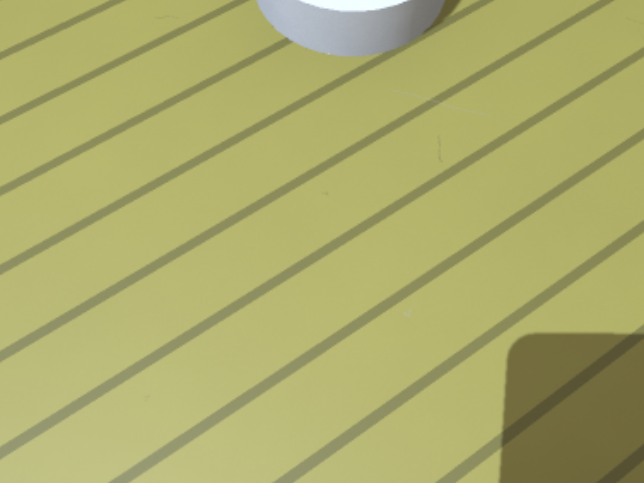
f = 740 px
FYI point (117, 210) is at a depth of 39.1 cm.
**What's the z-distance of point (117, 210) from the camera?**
39.1 cm

